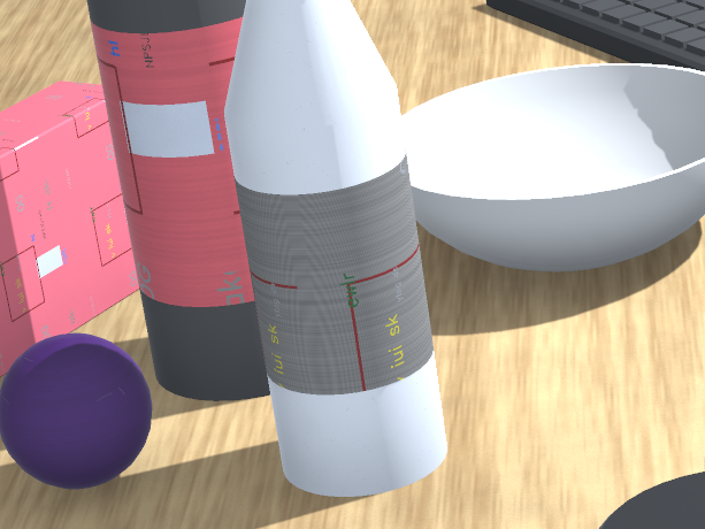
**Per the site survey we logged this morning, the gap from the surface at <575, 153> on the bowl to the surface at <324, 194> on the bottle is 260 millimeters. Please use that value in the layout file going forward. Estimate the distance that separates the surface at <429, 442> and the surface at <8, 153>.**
It comes to 200 millimeters.

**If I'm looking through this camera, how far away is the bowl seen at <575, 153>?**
The camera is 1010 millimeters from the bowl seen at <575, 153>.

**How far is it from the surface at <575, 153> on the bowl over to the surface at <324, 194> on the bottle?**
260 millimeters

